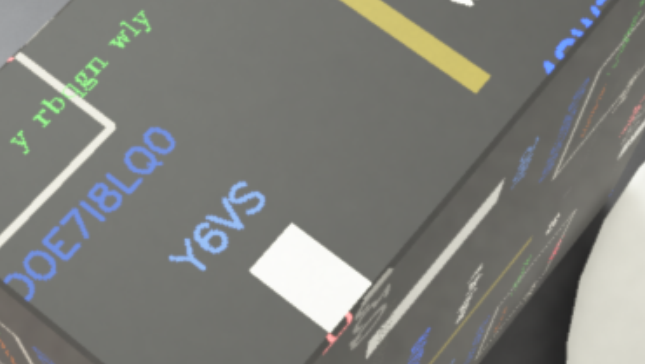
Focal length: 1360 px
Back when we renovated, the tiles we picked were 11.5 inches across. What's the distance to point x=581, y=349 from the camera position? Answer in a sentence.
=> The depth of point x=581, y=349 is 14.5 inches.
